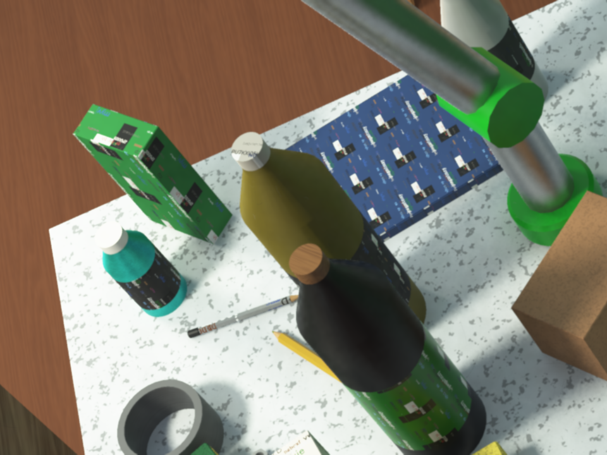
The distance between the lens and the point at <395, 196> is 2.34 m.
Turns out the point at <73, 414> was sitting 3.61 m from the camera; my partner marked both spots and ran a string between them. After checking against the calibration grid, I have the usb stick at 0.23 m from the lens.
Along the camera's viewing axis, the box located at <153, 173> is 2.42 m out.
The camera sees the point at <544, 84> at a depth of 2.44 m.
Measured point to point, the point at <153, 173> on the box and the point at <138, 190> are 0.09 m apart.
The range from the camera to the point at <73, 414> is 3.61 m.
